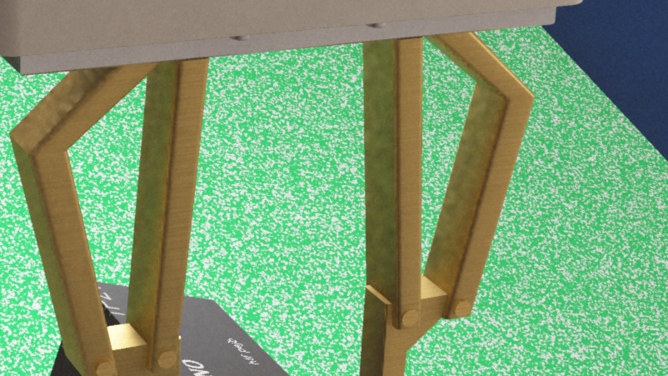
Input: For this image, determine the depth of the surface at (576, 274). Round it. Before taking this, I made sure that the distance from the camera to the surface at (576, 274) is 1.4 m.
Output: 1.4 m.
